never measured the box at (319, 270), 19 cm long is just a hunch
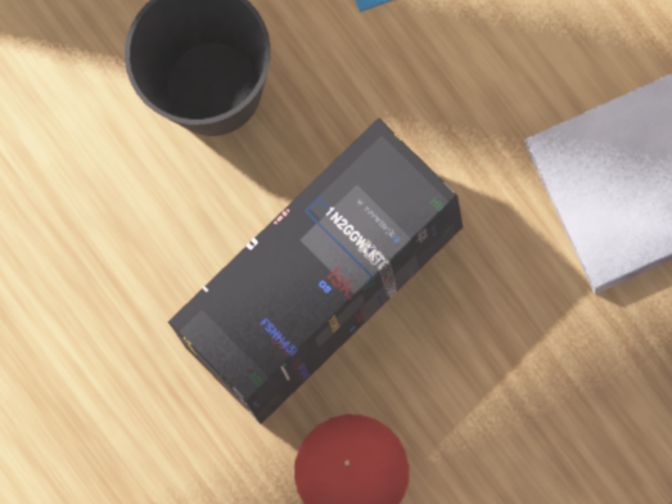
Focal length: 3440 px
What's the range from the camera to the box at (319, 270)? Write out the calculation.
Actual size ≈ 17.4 cm
Edges: (212, 374), (427, 165)
Apparent size = √((427 - 212)² + (374 - 165)²) = 300 px
Distance = focal length · actual size / apparent size = 3440 · 17.4 / 300 = 199.5 cm
